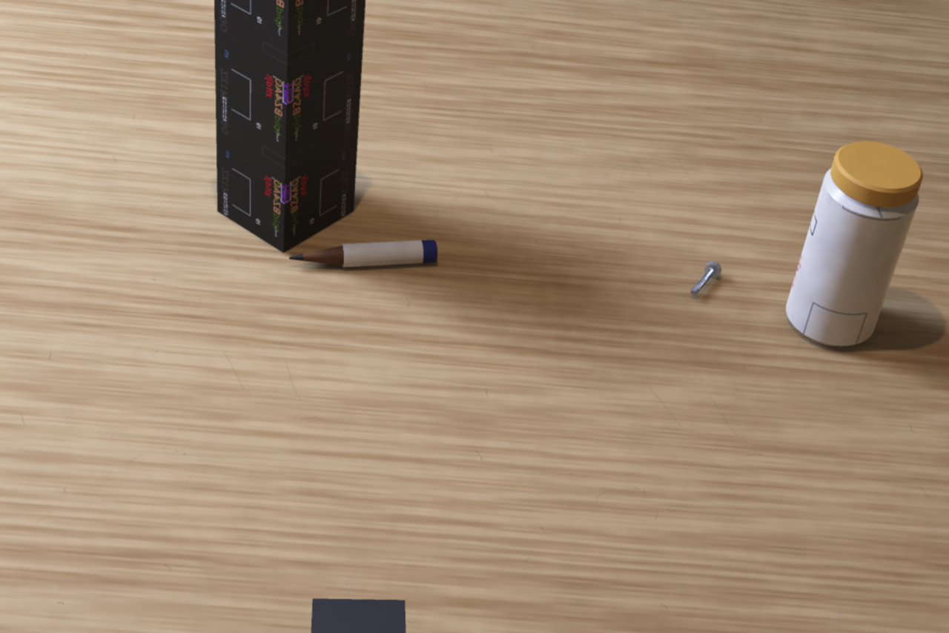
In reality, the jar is 6.2 centimetres wide.
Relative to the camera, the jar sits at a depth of 100.3 centimetres.
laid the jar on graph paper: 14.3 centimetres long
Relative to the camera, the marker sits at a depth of 107.1 centimetres.
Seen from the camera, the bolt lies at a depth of 110.1 centimetres.
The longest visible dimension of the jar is 14.3 centimetres.
